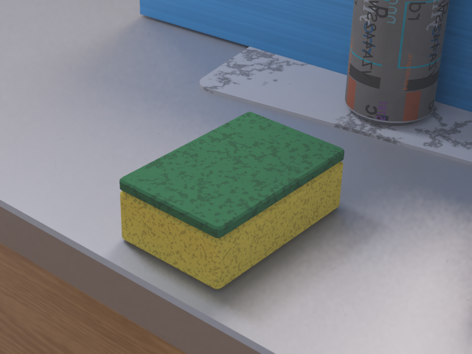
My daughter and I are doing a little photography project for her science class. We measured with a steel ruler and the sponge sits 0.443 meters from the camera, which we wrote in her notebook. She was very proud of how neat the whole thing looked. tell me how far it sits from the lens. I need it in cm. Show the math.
Distance = 44.3 cm (from the question)
No estimate is needed, so the answer is 44.3 cm.
